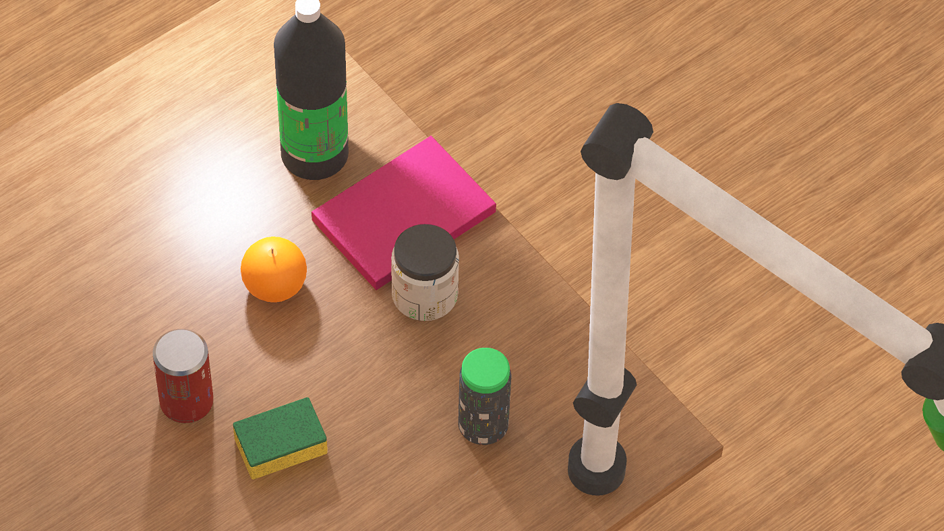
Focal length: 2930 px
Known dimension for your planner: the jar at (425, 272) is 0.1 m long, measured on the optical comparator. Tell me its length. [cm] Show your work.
Real span = 10.0 cm (from the question)
No estimate is needed, so the answer is 10.0 cm.
